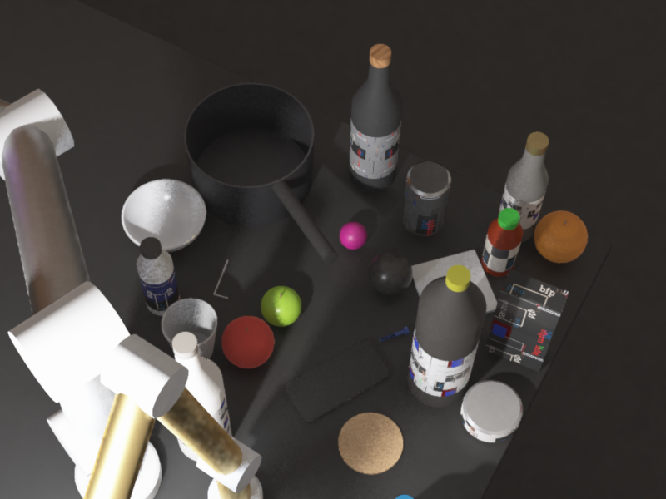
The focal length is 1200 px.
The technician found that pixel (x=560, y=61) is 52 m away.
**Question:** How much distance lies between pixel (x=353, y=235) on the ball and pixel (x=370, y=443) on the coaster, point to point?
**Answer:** about 0.33 m

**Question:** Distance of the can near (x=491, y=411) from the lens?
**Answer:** about 1.69 m

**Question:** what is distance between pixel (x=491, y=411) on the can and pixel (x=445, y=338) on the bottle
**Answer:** about 0.2 m

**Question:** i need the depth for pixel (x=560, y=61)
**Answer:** 52 m can't be right. It looks like about 3.26 m.

